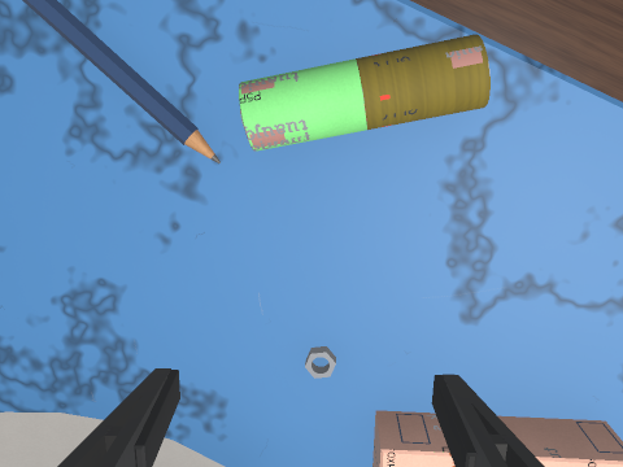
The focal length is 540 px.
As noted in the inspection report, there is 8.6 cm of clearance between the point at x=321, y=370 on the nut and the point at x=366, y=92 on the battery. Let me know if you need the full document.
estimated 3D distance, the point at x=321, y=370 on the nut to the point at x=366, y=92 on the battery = 8.6 cm
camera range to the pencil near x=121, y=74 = 14.5 cm
